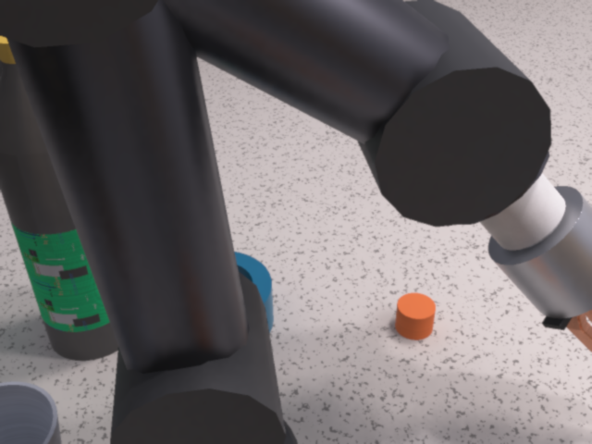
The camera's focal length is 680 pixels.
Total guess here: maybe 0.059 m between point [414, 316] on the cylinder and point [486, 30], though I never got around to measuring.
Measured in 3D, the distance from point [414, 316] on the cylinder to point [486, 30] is 0.89 m.
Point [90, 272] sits 0.609 m from the camera.
